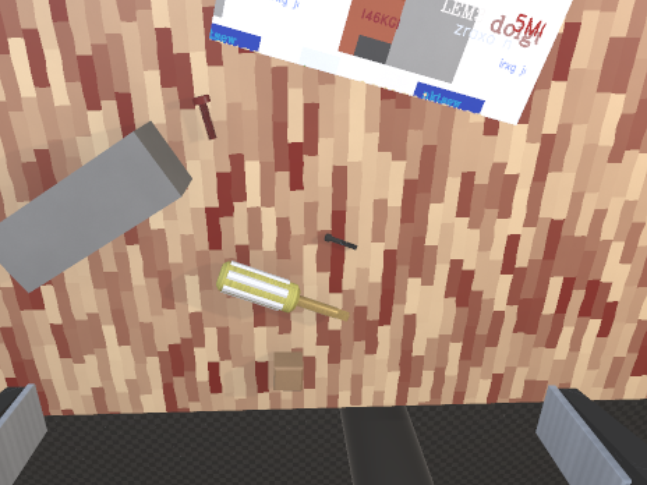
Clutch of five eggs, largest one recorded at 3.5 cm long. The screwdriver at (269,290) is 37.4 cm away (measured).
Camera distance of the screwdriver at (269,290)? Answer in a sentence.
That's 37.4 cm.
